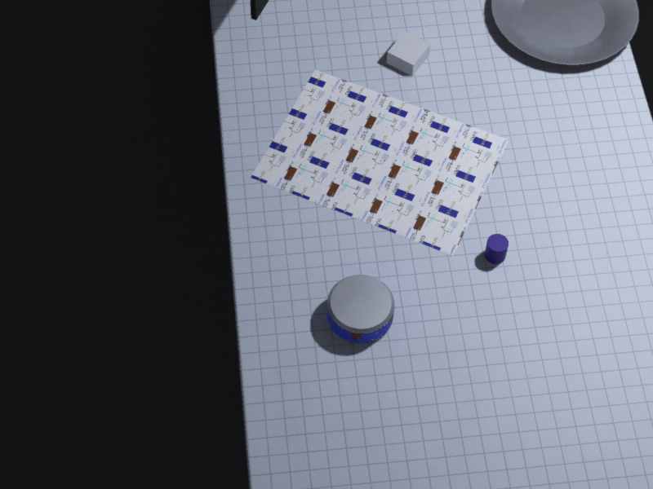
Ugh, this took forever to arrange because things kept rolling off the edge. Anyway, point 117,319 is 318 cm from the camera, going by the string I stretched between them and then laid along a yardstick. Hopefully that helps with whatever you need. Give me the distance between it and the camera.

318 cm

